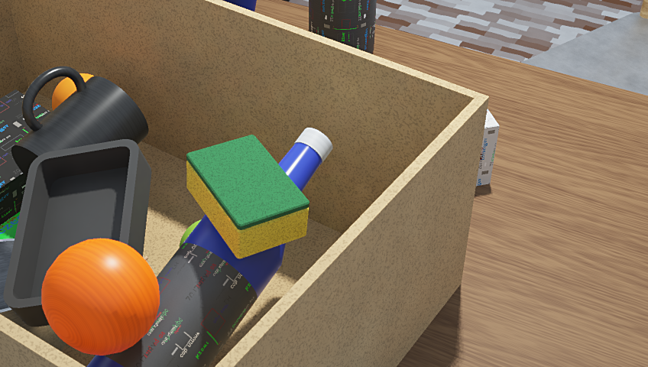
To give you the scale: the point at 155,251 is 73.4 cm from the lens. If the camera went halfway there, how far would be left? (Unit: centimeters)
36.7 cm

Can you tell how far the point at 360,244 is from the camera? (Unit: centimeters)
Roughly 51.2 cm

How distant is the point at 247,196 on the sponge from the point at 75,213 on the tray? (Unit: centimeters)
Roughly 14 cm

